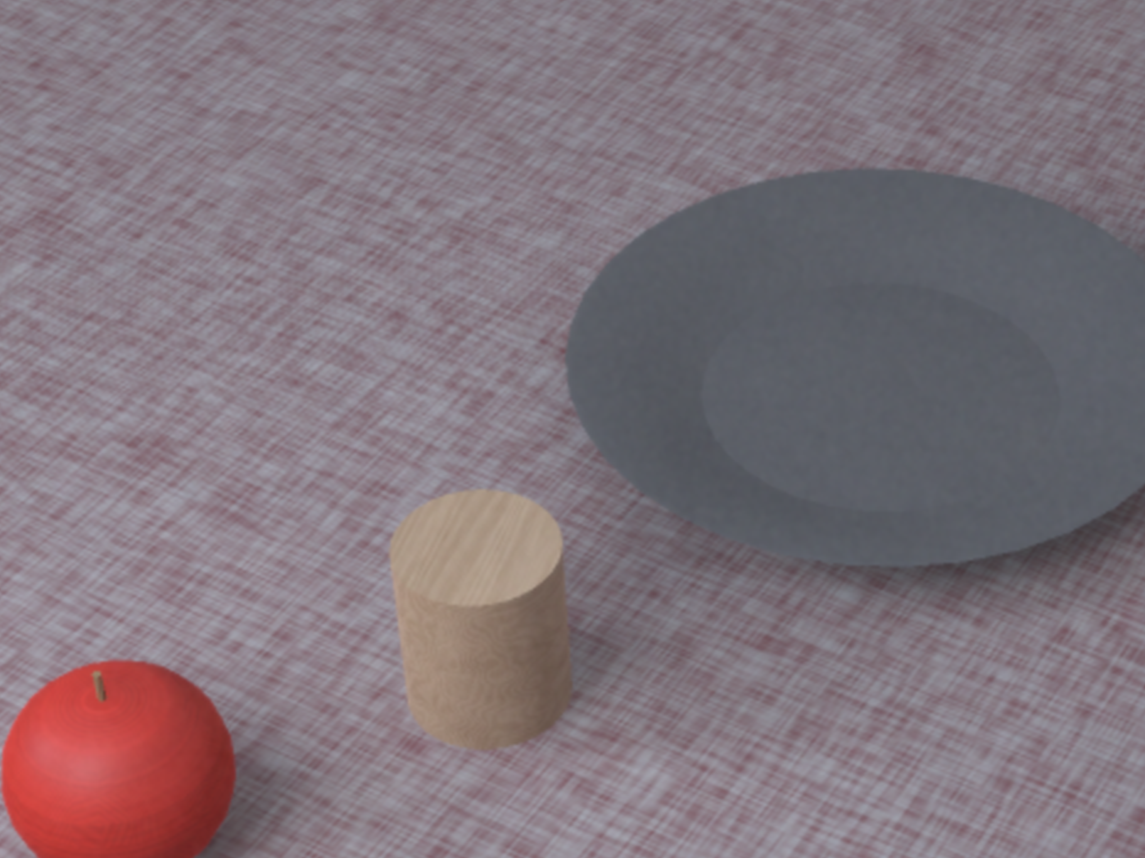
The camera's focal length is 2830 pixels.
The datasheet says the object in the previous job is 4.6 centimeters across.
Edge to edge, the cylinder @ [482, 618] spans 5.2 centimeters.
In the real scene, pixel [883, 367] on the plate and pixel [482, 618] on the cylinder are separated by 23.5 centimeters, point to point.
